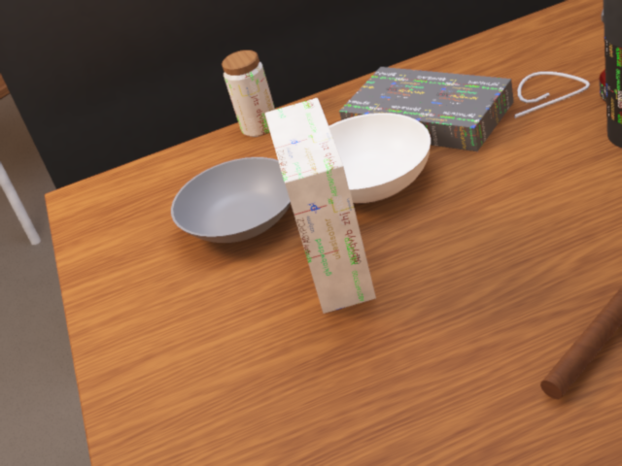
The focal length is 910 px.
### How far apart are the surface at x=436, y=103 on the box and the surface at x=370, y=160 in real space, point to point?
Approximately 0.4 ft

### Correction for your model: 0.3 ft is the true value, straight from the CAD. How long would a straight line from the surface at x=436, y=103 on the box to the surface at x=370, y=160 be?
0.3 ft

